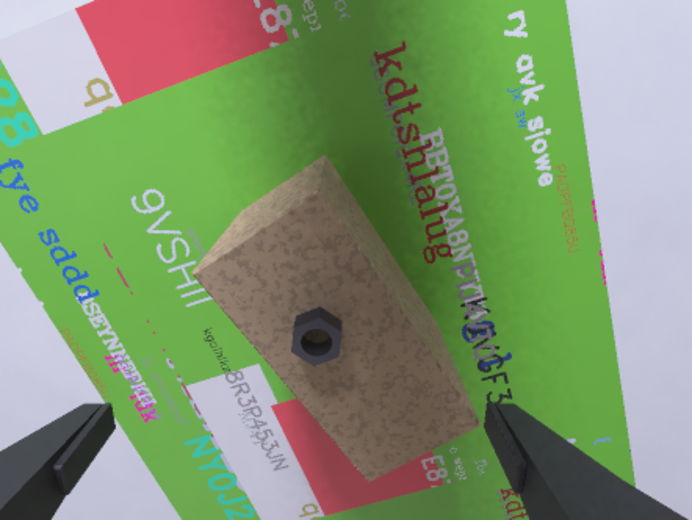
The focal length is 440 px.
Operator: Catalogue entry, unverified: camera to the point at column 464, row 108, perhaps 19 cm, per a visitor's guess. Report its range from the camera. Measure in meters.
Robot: 0.207 m
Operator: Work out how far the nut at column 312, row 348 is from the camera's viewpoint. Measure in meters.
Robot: 0.151 m
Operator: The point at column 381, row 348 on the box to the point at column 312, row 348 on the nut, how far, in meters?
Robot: 0.025 m
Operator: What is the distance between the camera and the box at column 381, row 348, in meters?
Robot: 0.157 m
